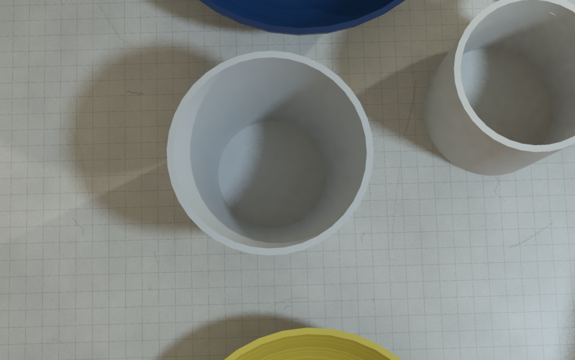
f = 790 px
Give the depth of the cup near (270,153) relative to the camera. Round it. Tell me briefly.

That's 42 centimeters.

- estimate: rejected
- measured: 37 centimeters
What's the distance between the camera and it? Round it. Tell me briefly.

37 centimeters, going by the figure you gave.

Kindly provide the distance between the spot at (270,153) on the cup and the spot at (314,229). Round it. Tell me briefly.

It comes to 6 centimeters.

